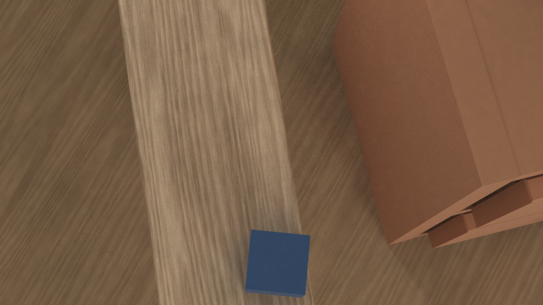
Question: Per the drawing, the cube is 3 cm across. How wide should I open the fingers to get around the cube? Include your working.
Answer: True size = 3.0 cm (your figure)
So the width is 3.0 cm.
